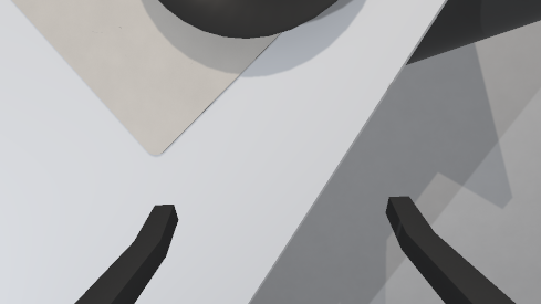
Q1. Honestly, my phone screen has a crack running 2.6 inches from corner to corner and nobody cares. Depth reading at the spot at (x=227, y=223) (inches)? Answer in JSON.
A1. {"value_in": 11.1}

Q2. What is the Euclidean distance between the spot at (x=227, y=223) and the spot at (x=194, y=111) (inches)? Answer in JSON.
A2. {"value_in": 4.2}

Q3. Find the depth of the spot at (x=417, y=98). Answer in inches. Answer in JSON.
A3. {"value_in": 42.4}

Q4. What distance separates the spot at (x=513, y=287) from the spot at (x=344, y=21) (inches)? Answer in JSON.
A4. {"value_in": 54.5}

